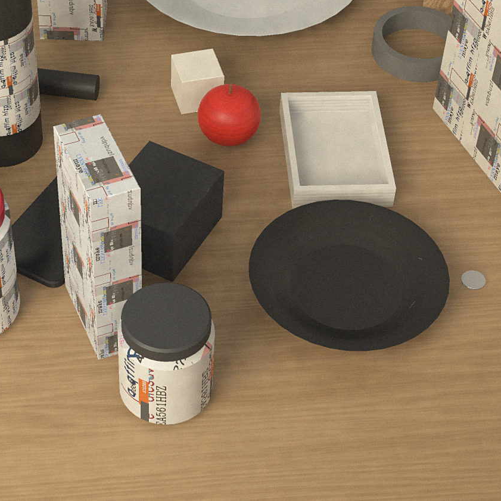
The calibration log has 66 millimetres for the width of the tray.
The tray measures 66 millimetres across.
